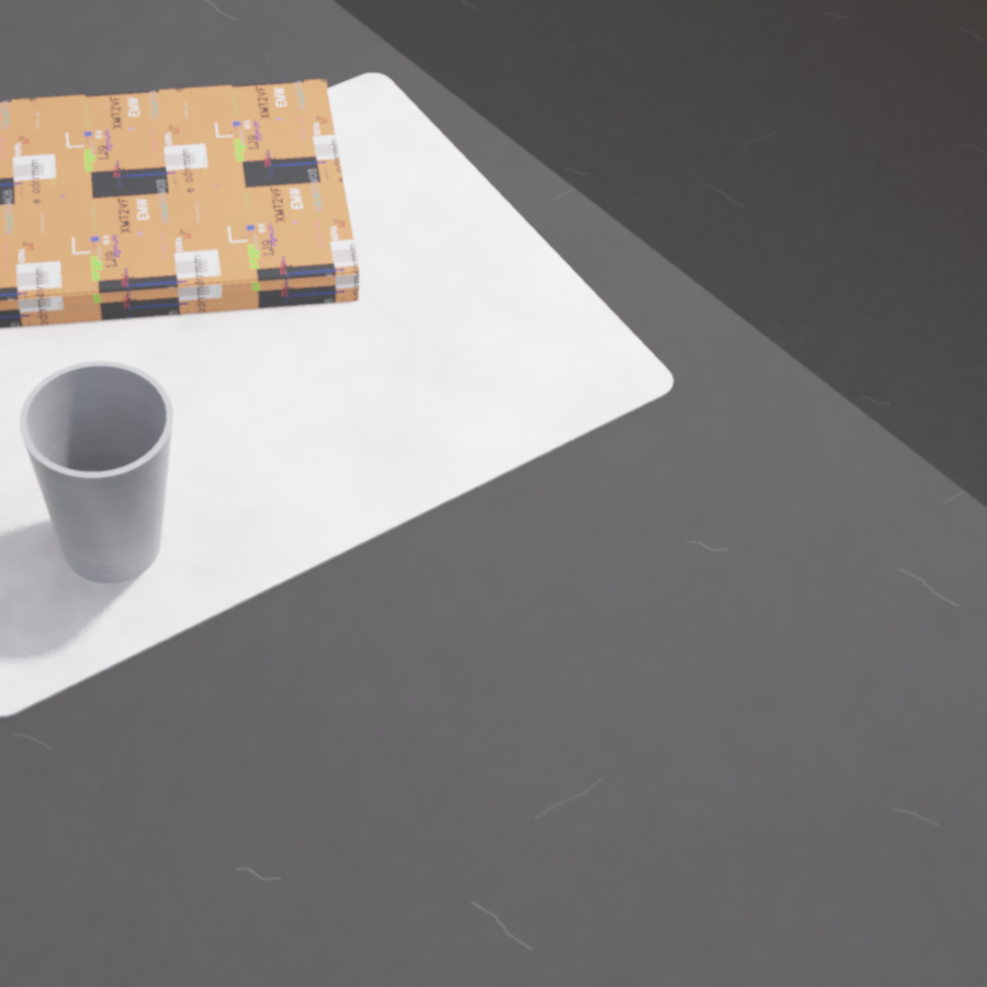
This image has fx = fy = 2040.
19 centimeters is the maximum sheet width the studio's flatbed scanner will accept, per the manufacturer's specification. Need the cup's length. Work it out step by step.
Distance from the camera: about 95.6 cm
Edges: (96, 361), (96, 581)
Apparent size = 581 - 361 = 220 px
Physical size = distance from the camera * apparent size / focal length = 95.6 * 220 / 2040 = 10.3 cm
